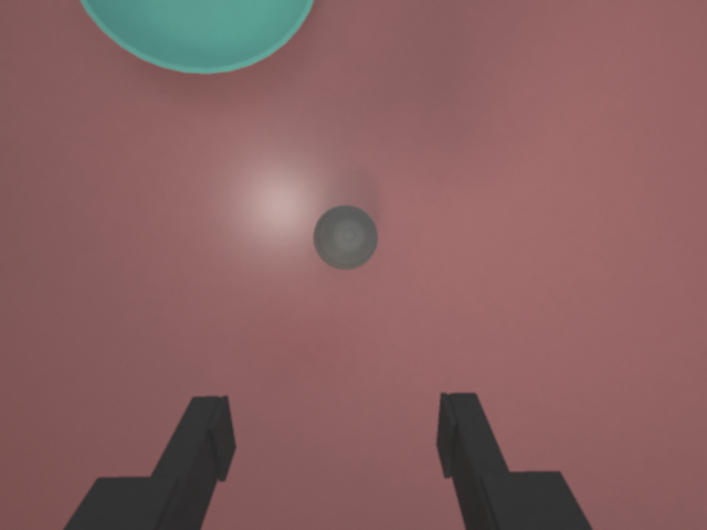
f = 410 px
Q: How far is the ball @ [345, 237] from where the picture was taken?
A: 229 millimetres
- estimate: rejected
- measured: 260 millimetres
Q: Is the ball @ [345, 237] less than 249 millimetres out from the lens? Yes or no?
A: No
